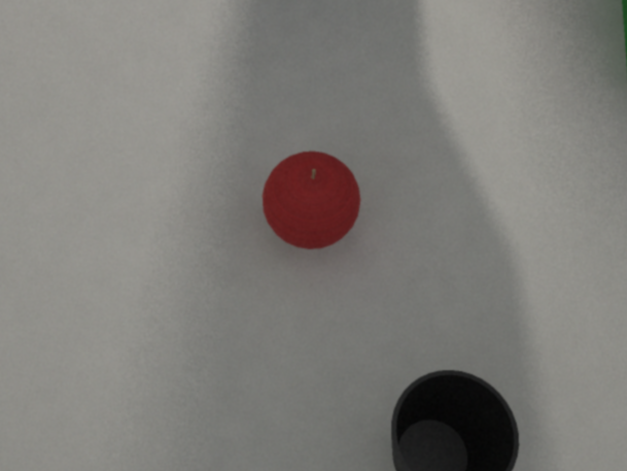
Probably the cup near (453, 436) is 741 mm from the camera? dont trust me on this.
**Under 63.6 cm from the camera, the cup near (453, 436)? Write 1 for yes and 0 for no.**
1

